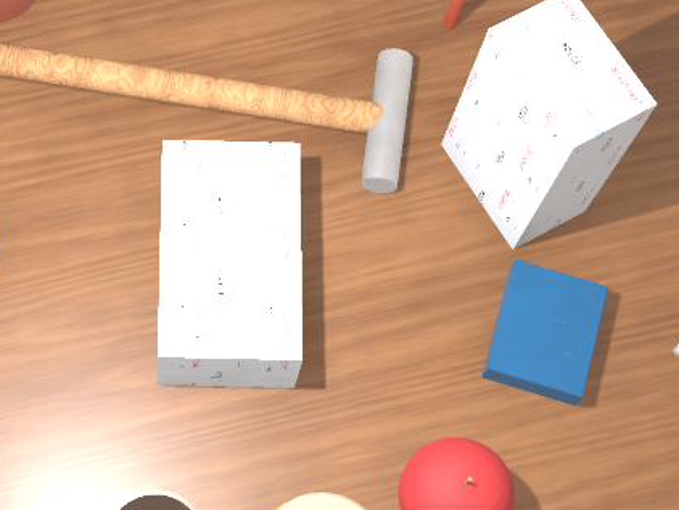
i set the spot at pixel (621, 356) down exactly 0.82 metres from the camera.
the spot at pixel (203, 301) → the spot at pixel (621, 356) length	0.227 metres.
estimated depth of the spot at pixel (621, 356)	0.82 metres.
